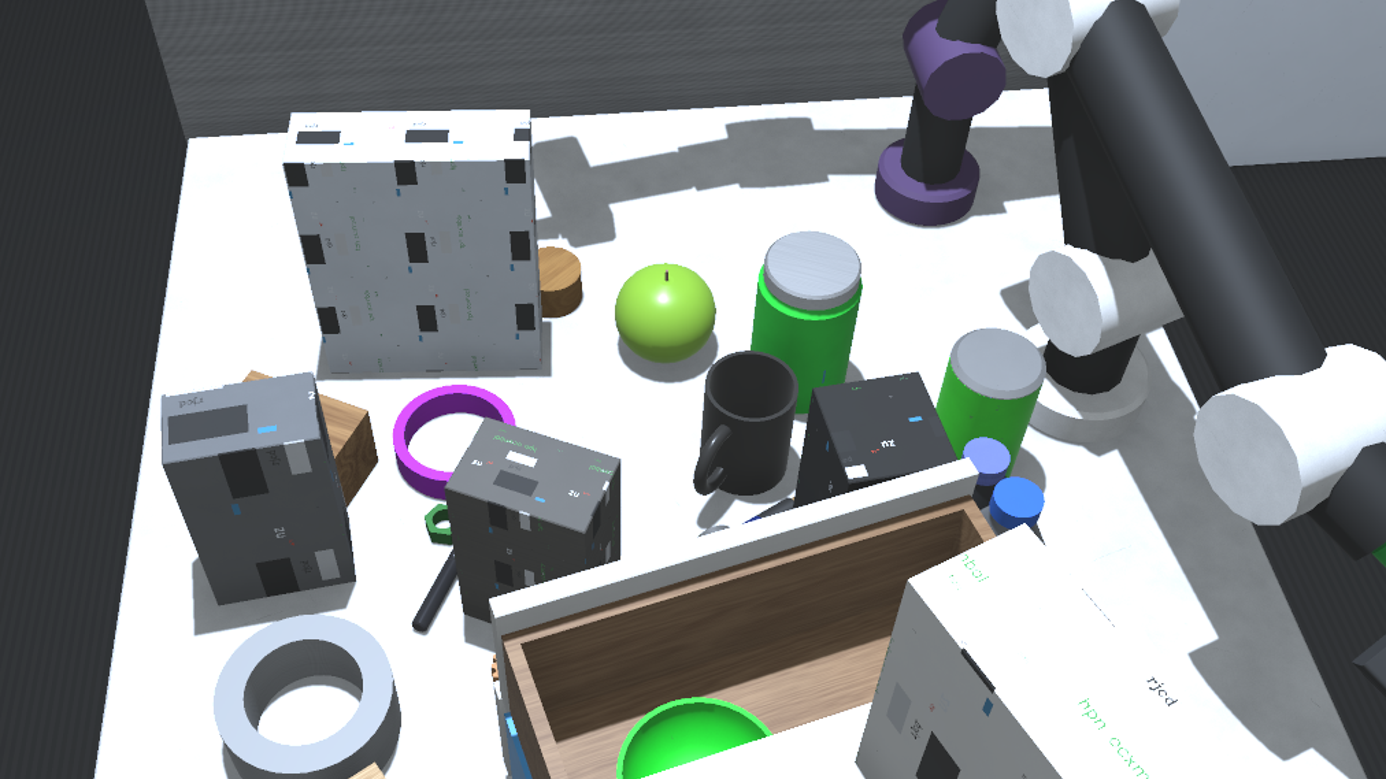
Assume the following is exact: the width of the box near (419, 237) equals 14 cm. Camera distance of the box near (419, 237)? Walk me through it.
Actual size ~ 14.0 cm (as stated)
Opposite edges: (300, 243), (537, 239)
Size in the image = sqrt((537 - 300)**2 + (243 - 239)**2) = 237 px
Focal length ~ 1440 px
Depth = focal length * actual size / size in the image = 1440 * 14.0 / 237 = 85.1 cm
